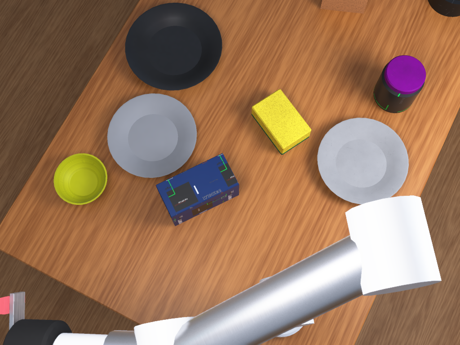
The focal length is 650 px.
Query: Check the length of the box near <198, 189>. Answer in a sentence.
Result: I'd say 13.2 cm.
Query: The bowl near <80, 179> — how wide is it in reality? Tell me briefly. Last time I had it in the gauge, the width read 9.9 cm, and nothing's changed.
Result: Based on your figure, 9.9 cm.
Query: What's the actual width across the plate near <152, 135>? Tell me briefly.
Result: 16.9 cm
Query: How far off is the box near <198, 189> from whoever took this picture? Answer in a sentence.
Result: It's 115.1 cm away.
